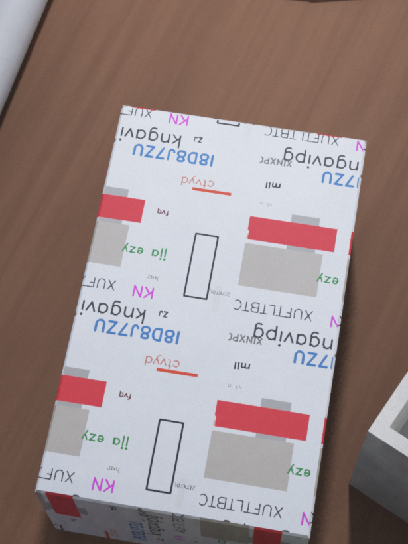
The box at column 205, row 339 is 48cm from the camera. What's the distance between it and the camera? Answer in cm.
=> 48cm
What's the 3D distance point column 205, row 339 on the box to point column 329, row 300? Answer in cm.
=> 4.8cm
